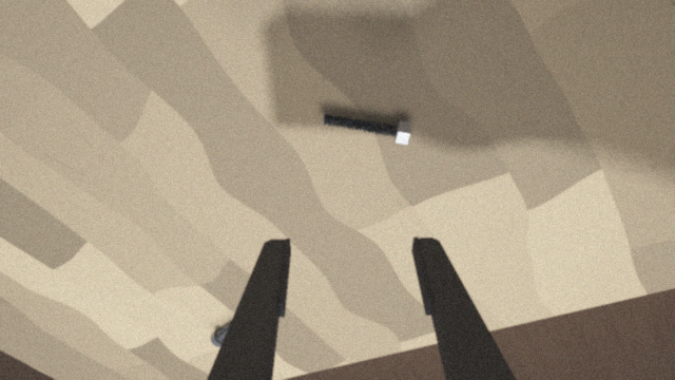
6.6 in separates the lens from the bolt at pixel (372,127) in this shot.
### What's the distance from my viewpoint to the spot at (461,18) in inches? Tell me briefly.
The camera is 5.7 in from the spot at (461,18).

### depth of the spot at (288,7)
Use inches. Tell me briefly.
That's 5.8 in.

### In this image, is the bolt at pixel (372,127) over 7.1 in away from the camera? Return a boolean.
false

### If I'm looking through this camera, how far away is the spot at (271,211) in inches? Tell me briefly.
The camera is 8.3 in from the spot at (271,211).

